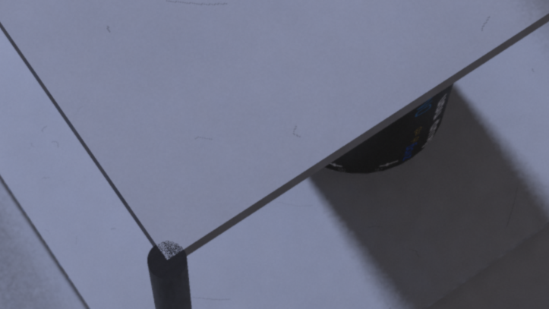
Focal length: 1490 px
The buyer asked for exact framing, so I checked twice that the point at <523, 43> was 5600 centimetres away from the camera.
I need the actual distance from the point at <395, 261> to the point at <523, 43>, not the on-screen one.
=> 11.2 centimetres
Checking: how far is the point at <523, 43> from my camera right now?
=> 5600 centimetres can't be right. It looks like about 63.2 centimetres.
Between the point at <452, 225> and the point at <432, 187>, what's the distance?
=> 1.8 centimetres
